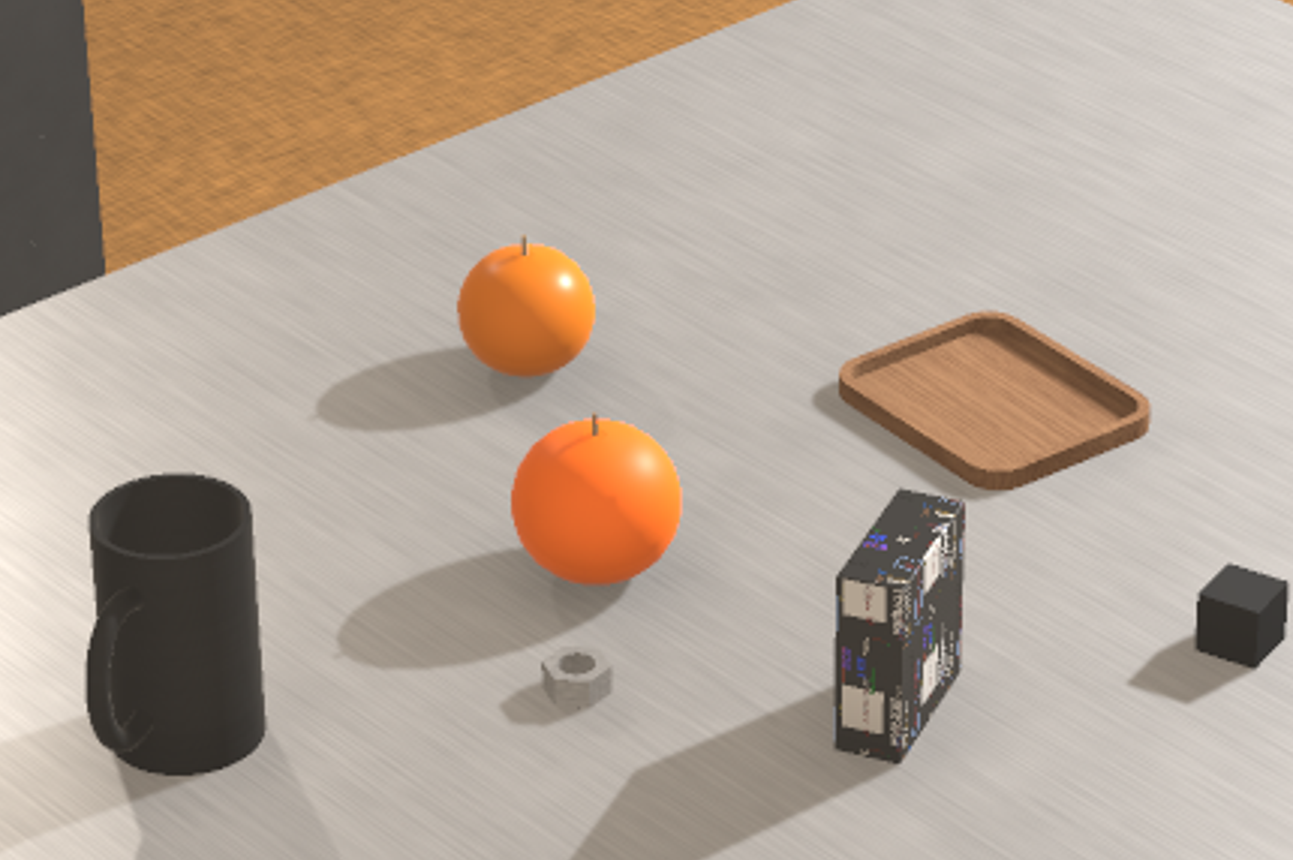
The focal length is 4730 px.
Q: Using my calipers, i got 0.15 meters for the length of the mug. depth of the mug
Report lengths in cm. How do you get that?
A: Actual size: about 15.0 cm (your figure)
Edge pixels: (174, 473), (174, 774)
Size in pixels = 774 - 473 = 301 px
Distance from the camera = focal length * actual size / size in pixels = 4730 * 15.0 / 301 = 235.7 cm
